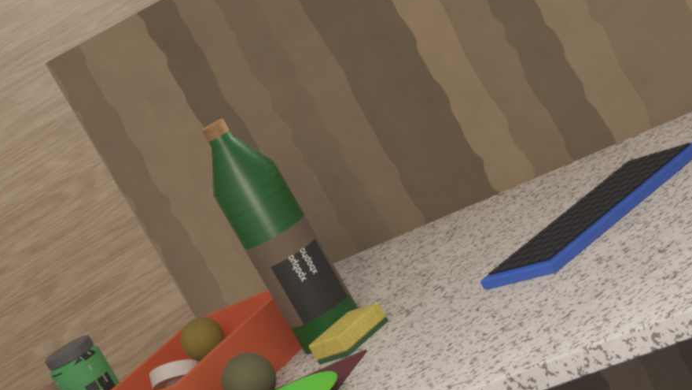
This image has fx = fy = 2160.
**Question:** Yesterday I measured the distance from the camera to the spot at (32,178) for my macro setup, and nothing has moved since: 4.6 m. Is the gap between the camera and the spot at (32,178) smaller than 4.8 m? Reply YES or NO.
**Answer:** YES

